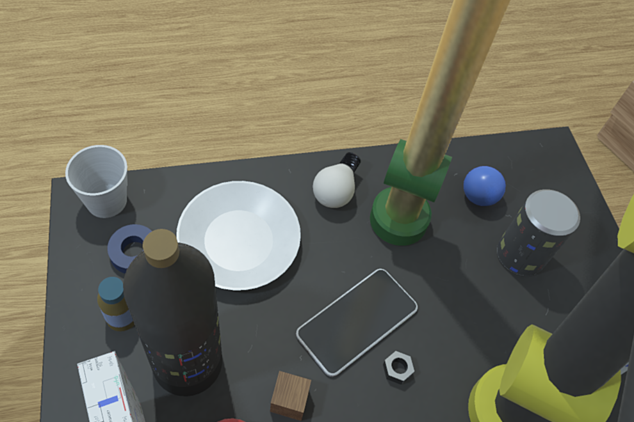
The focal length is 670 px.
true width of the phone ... 7.4 cm
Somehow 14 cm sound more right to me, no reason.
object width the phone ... 7.4 cm
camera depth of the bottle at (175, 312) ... 60.9 cm
